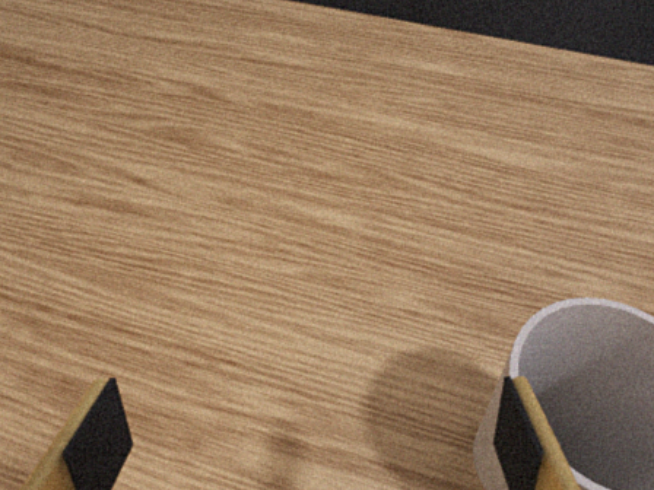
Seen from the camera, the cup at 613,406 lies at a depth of 22.5 centimetres.
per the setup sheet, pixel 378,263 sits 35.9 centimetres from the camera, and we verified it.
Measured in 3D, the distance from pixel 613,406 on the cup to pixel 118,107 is 45.4 centimetres.
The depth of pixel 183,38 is 53 centimetres.
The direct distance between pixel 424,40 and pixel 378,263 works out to 29.5 centimetres.
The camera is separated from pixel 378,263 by 35.9 centimetres.
